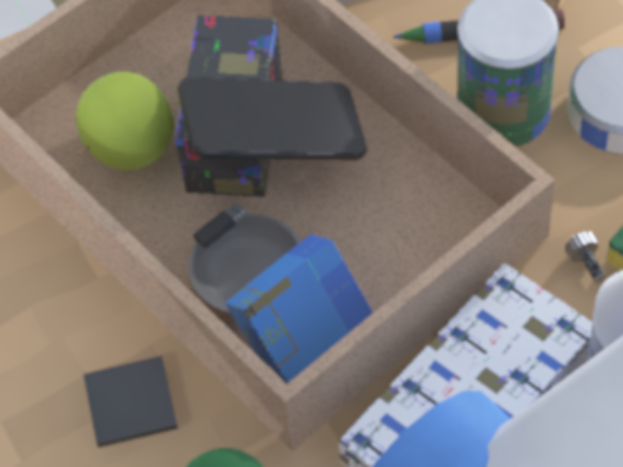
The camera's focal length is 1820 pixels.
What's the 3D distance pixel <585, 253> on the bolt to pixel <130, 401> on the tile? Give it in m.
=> 0.35 m or so.
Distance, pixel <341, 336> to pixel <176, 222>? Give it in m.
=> I'd say 0.17 m.
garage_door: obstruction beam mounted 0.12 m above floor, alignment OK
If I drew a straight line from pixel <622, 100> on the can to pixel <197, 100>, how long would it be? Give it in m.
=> They're about 0.33 m apart.
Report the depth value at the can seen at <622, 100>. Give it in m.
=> It's about 1.39 m away.
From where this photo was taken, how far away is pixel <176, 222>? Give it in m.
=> Around 1.39 m.
